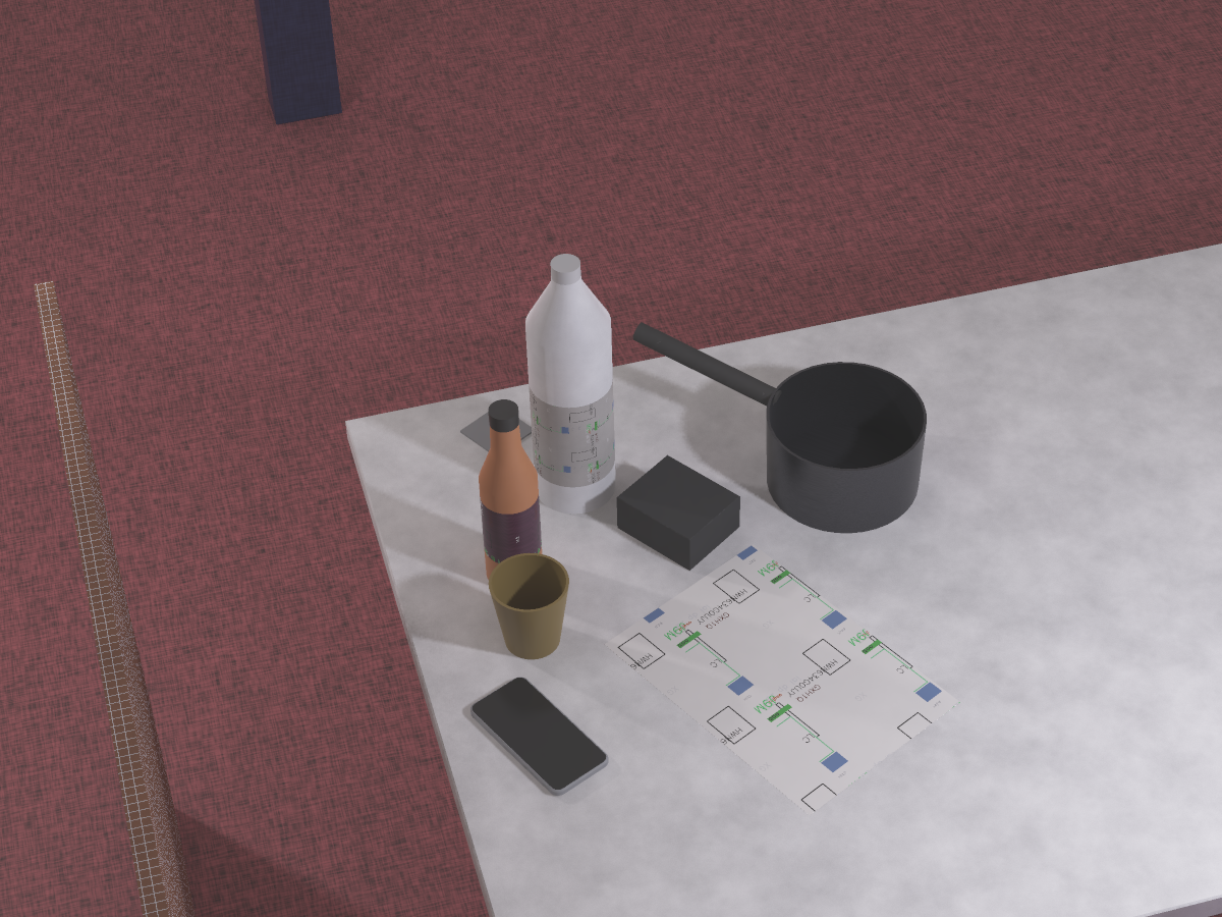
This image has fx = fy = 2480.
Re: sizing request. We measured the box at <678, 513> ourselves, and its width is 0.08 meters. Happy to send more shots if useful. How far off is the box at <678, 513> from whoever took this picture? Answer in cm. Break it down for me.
True size ≈ 8.0 cm, as given
Opposite edges: (632, 484), (724, 539)
Apparent size = √((724 − 632)² + (539 − 484)²) = 107 px
Distance from the camera = focal length × true size ÷ apparent size = 2480 × 8.0 ÷ 107 = 185.4 cm
